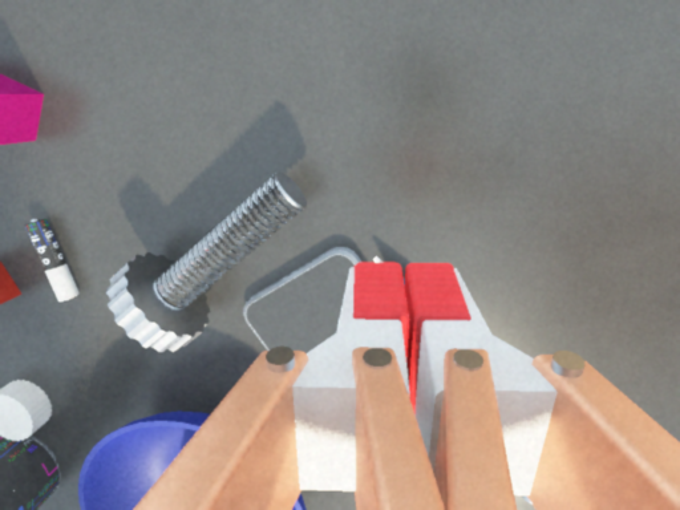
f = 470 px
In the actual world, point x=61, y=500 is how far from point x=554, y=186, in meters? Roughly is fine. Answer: about 0.36 m
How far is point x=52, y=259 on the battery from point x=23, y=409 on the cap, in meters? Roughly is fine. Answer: about 0.1 m
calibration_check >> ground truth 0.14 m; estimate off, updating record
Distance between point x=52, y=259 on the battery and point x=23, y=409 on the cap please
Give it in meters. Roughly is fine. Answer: 0.14 m
